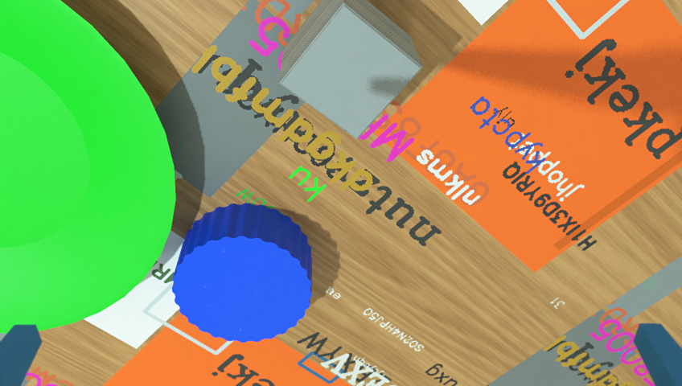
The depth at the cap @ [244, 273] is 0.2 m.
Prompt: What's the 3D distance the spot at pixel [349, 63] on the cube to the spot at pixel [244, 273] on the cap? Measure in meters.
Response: Straight line: 0.08 m.

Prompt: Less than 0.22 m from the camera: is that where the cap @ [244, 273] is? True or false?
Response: true

